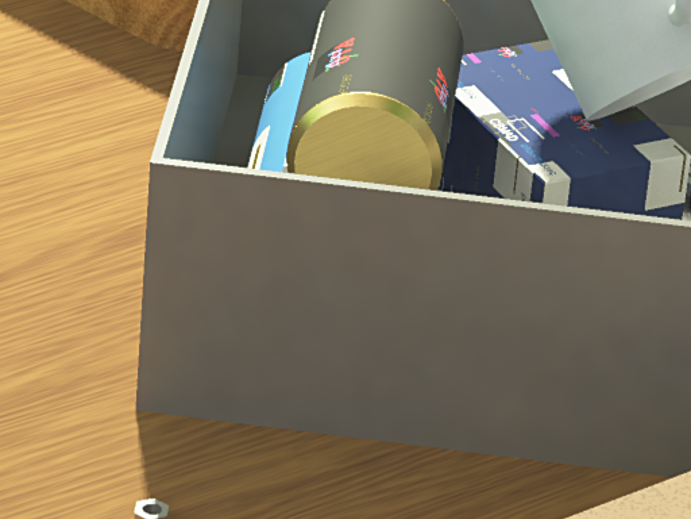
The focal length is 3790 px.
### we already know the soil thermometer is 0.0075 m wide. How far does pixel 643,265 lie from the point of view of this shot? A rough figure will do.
1.5 m

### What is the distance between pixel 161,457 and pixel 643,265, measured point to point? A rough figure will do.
0.2 m

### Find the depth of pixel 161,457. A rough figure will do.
1.6 m

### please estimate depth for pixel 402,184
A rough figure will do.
1.6 m

